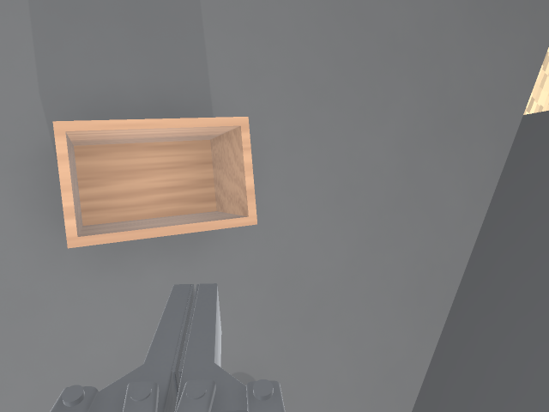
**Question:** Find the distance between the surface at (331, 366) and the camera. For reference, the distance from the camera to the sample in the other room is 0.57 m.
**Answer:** 0.341 m

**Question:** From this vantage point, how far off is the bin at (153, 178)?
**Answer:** 0.28 m

